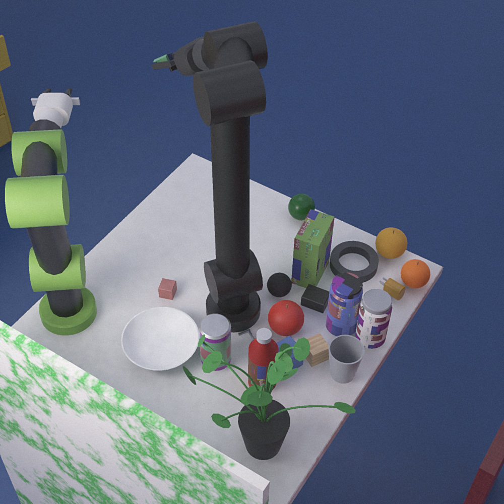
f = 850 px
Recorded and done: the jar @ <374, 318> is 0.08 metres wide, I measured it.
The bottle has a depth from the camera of 2.07 metres.
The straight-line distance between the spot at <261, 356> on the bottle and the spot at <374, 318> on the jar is 0.32 metres.
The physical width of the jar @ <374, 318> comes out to 0.08 metres.
